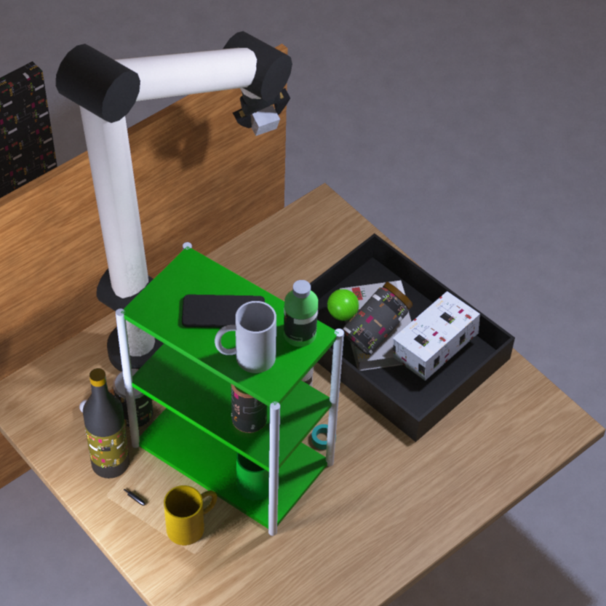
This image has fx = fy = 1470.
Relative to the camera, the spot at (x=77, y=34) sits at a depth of 4.6 metres.
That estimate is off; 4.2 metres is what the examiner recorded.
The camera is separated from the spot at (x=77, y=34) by 4.2 metres.
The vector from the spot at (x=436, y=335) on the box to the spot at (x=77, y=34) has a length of 1.9 metres.
